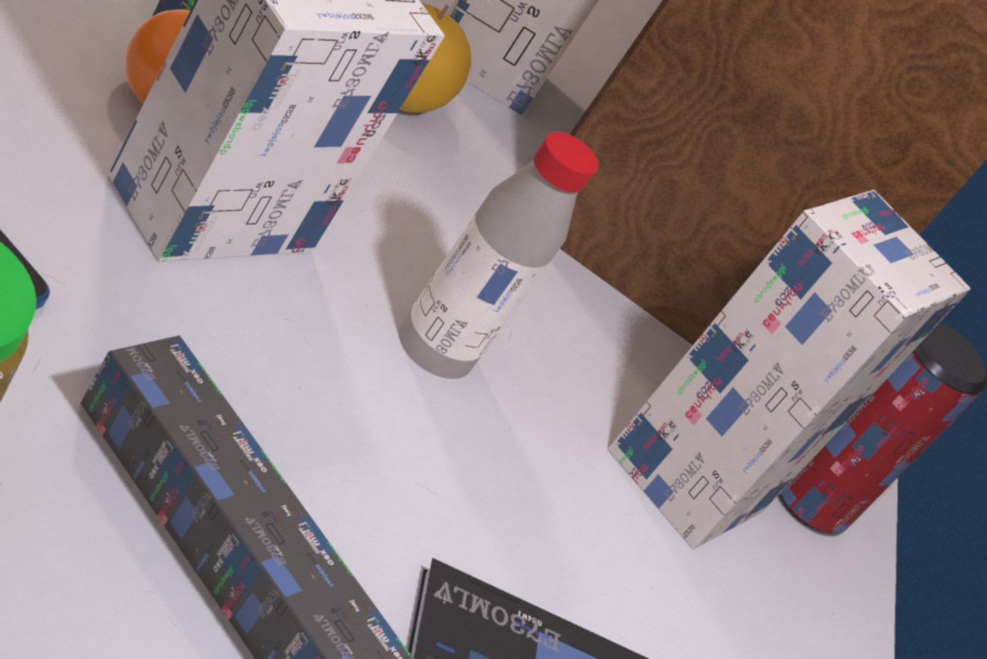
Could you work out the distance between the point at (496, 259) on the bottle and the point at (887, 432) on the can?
~244 millimetres

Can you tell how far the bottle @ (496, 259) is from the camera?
~917 millimetres

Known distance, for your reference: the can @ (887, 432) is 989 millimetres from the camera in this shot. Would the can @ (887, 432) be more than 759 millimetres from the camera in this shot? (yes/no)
yes

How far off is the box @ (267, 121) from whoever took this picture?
~876 millimetres

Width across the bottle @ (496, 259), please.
~45 millimetres

